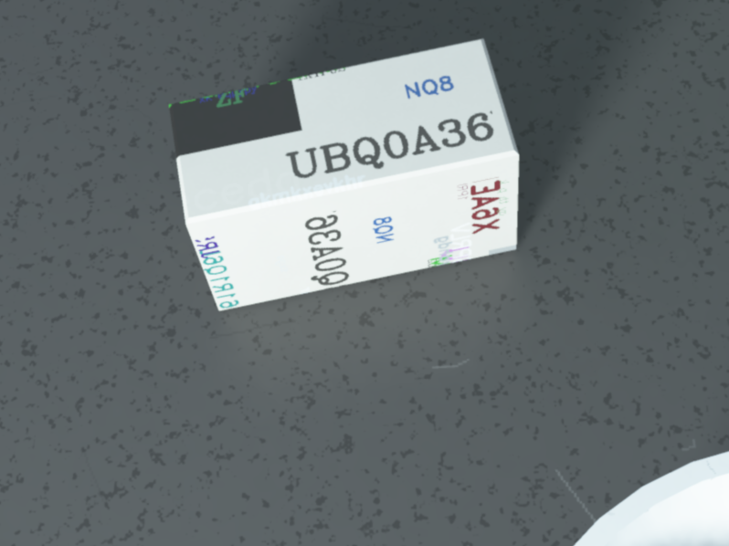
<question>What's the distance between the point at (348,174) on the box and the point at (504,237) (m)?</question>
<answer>0.046</answer>
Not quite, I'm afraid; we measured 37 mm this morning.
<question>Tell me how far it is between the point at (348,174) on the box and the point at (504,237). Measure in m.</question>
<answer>0.037</answer>
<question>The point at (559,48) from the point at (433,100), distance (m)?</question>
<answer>0.054</answer>
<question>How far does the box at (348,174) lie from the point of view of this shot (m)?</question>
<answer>0.221</answer>
